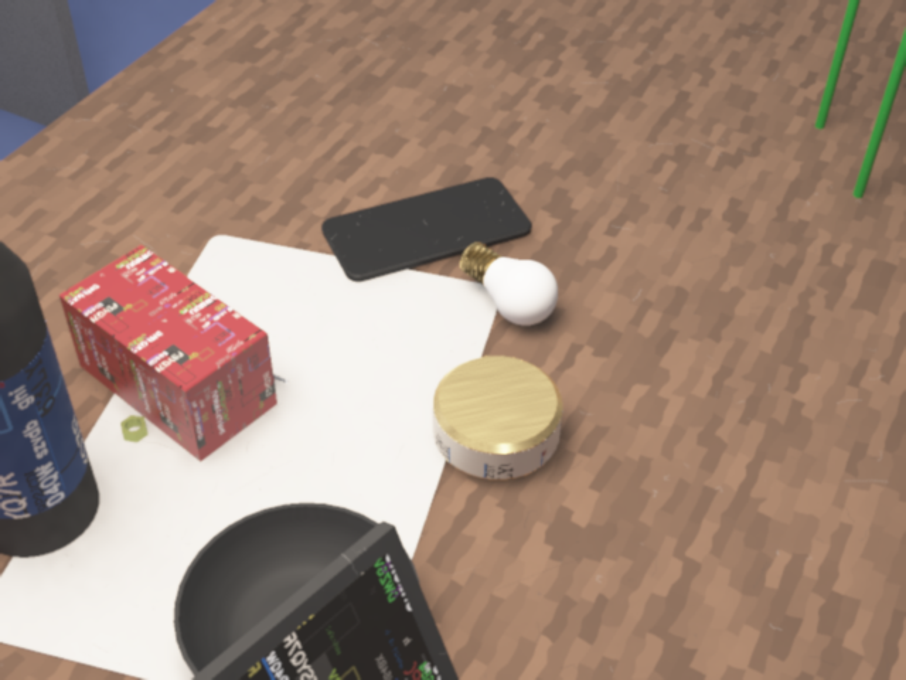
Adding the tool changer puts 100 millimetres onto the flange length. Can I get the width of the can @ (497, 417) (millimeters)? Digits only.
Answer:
82
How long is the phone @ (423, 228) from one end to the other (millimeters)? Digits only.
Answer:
155
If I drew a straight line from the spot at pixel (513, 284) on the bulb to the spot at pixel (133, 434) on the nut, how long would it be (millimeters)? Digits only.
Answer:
279
